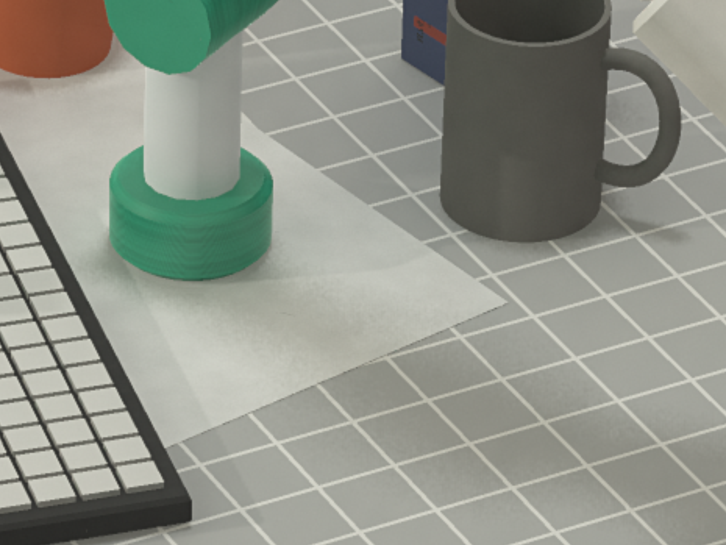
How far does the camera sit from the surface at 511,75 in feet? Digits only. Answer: 10.5
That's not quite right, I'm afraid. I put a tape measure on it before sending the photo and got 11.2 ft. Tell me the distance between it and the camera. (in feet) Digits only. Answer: 11.2
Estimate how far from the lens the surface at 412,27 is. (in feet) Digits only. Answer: 11.8
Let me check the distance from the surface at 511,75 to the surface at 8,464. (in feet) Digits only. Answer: 1.1
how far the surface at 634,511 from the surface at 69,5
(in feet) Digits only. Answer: 1.5
